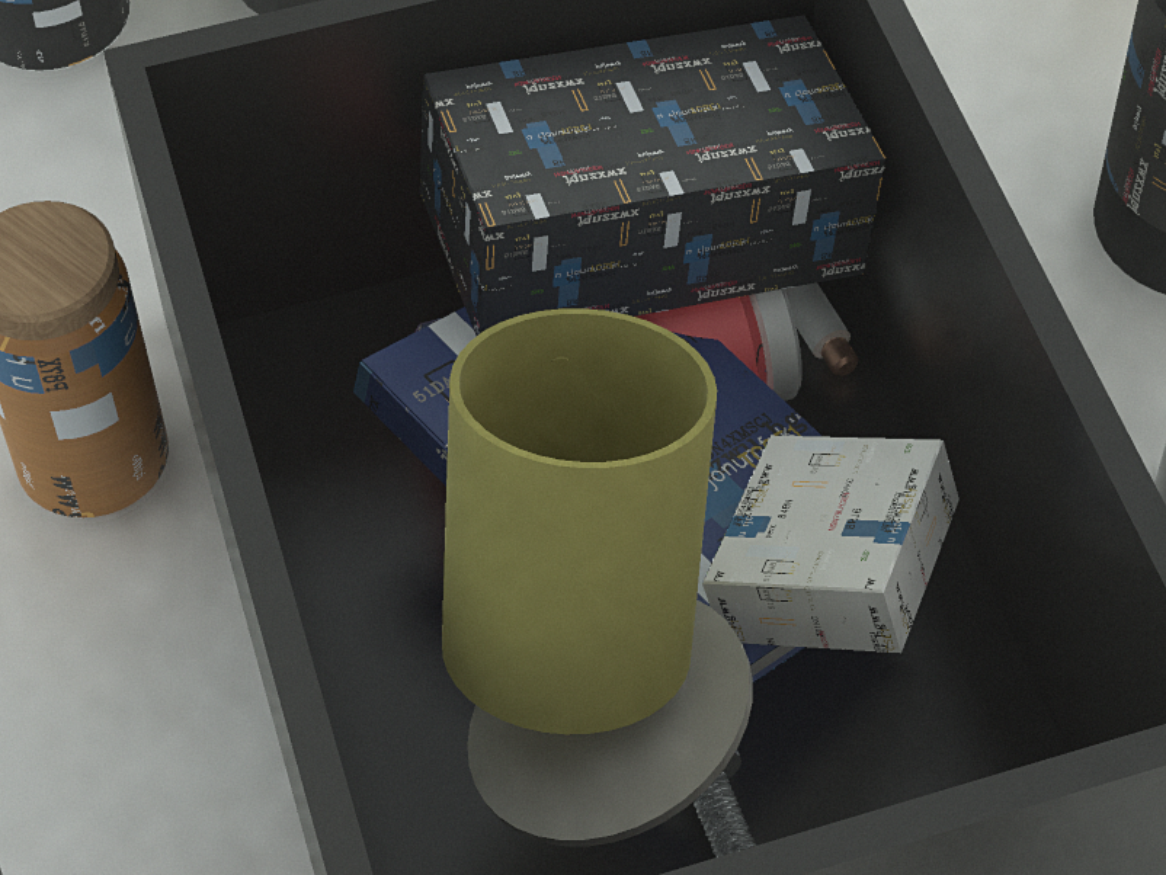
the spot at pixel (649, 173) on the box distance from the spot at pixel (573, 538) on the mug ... 22 centimeters
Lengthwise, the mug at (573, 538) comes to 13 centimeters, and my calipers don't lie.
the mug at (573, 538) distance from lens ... 79 centimeters
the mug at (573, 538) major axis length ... 13 centimeters
